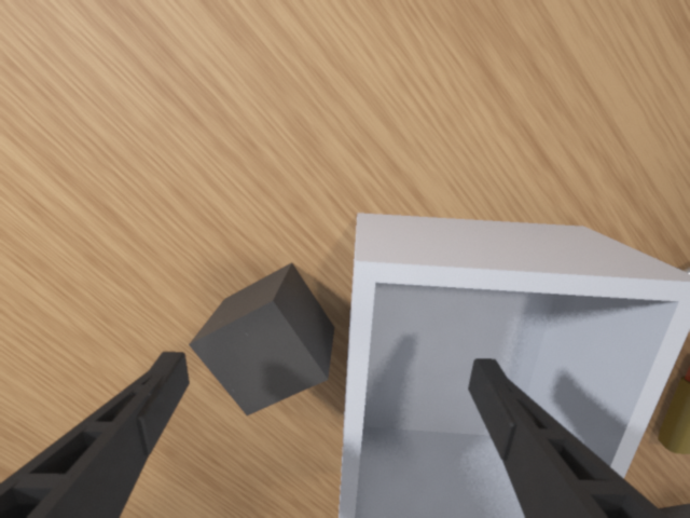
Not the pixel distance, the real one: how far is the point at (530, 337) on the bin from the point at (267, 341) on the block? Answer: 12.8 cm or so.
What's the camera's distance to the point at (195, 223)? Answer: The point at (195, 223) sits about 16.9 cm away.
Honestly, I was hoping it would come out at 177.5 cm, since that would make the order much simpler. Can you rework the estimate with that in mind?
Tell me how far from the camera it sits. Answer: It's about 16.9 cm away.
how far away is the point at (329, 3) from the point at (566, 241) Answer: Straight line: 12.8 cm.
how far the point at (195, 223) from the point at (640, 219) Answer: About 20.1 cm, straight-line.
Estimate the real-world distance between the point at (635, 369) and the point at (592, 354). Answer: 2.2 cm or so.
